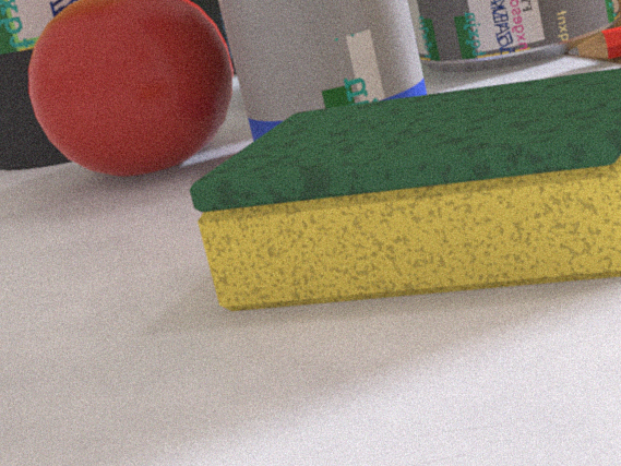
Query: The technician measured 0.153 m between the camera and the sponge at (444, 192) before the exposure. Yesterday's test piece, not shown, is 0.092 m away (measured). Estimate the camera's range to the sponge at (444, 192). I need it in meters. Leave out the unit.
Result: 0.153
